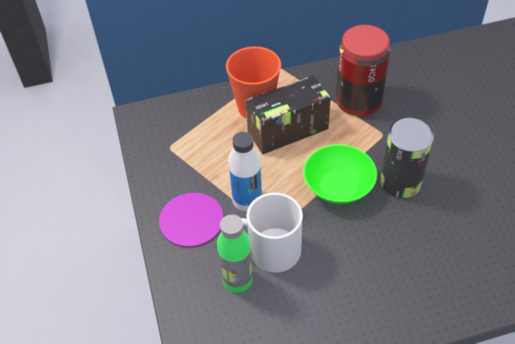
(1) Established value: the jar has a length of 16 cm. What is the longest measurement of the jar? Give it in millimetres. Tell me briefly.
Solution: 160 millimetres.
